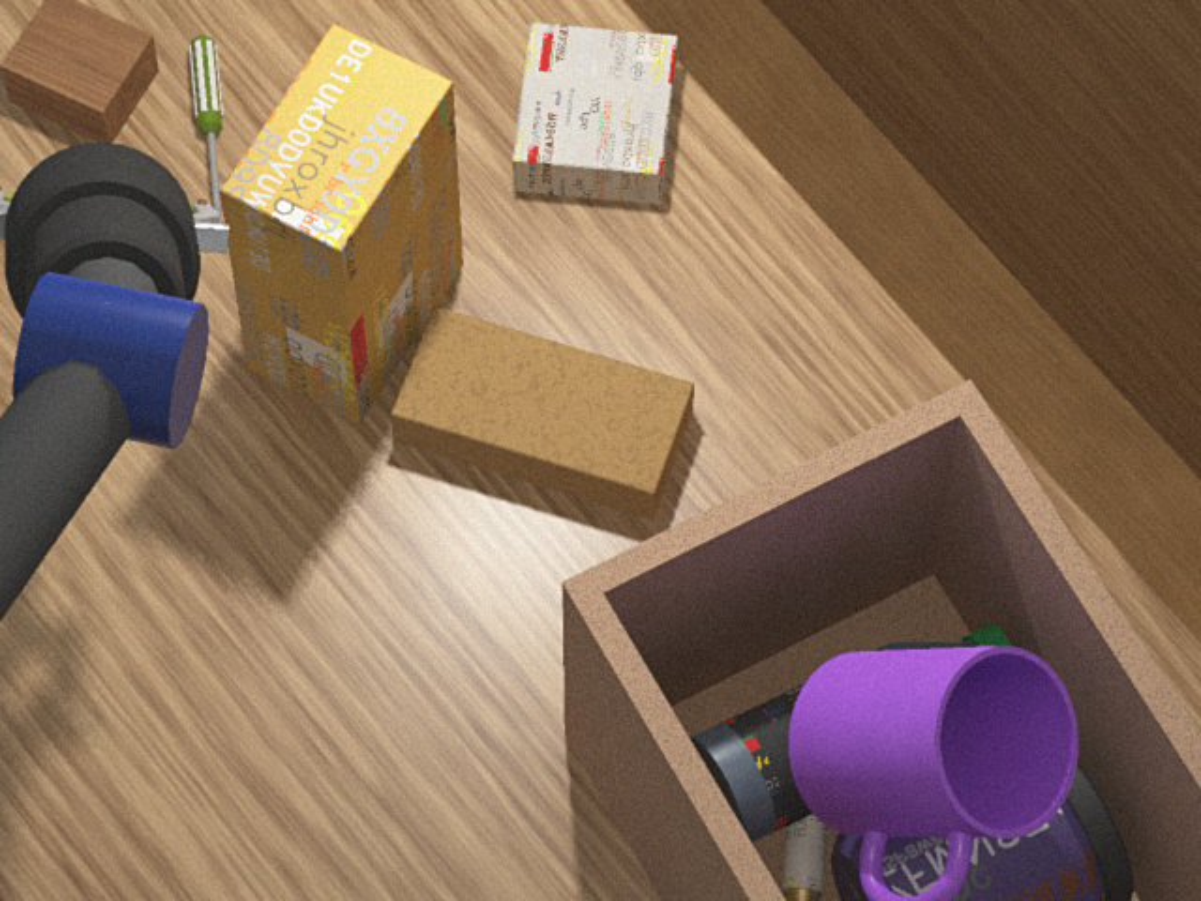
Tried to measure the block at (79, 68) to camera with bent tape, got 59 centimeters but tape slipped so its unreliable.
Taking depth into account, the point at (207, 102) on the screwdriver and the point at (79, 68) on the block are 6 centimeters apart.
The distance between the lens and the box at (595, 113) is 213 centimeters.
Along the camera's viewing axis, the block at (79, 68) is 214 centimeters out.
